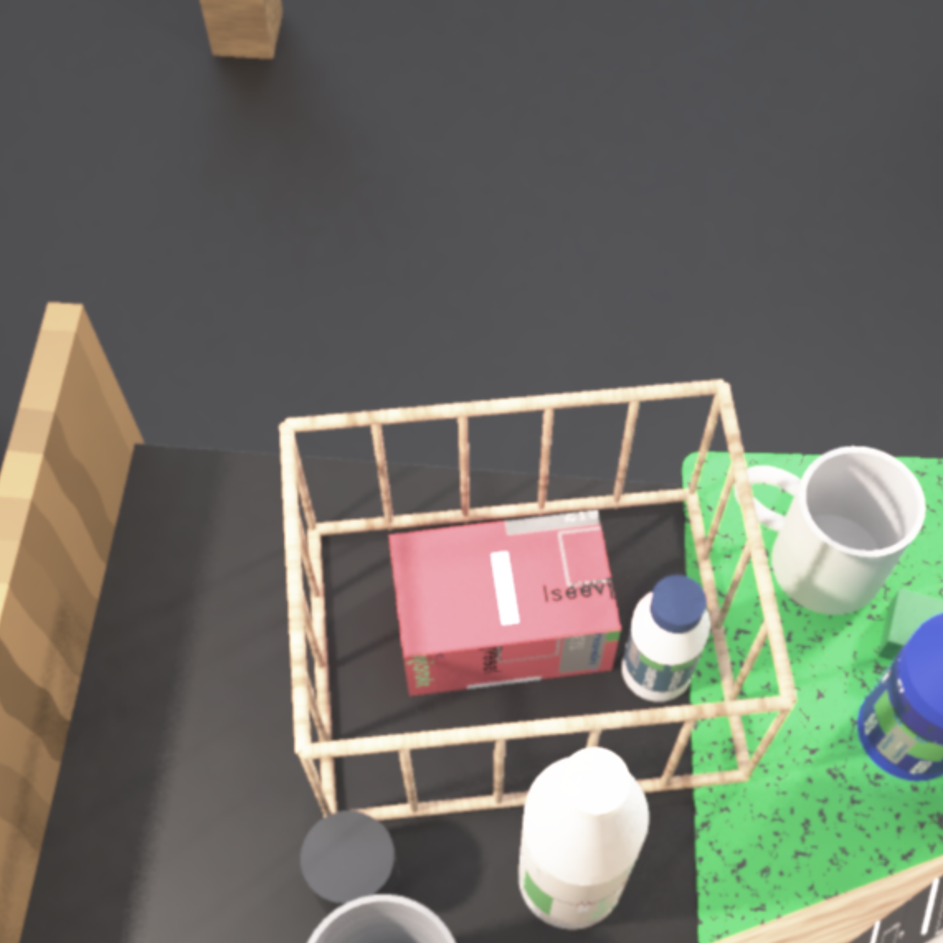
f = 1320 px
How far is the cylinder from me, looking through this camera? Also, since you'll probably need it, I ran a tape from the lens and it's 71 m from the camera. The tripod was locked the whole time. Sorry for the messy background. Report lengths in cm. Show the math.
71 m can't be right, so I'll go by the picture.
Real span ≈ 4.9 cm
Edge pixels: (302, 871), (392, 847)
Apparent span = √((392 - 302)² + (871 - 847)²) = 93 px
Distance from the camera = focal length · real span / apparent span = 1320 · 4.9 / 93 = 69.5 cm
